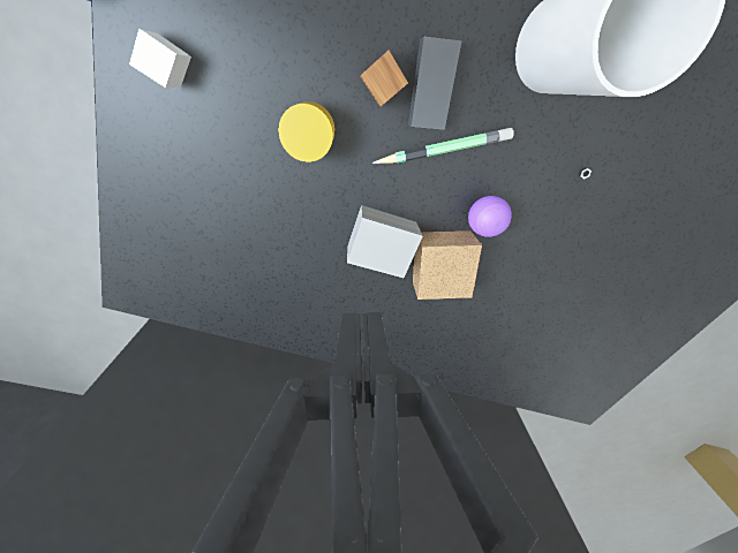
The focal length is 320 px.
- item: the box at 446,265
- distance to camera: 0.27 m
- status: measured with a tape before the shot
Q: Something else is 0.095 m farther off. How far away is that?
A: 0.365 m
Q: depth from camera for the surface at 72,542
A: About 0.256 m
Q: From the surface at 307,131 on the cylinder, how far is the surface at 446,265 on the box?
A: About 0.15 m
